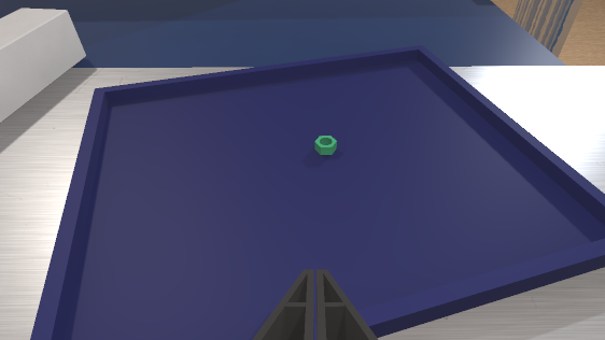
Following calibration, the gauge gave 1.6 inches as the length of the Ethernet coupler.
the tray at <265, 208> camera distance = 7 inches
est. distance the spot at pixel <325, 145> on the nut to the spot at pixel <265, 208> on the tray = 2 inches
